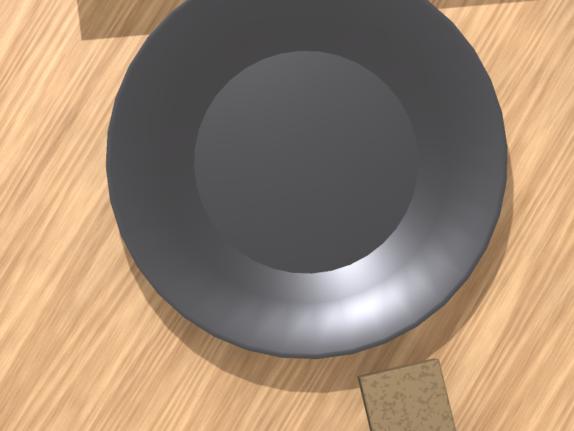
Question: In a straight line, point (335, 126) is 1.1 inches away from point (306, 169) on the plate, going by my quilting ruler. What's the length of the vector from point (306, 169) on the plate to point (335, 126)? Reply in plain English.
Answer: According to the information above, 1.1 inches.

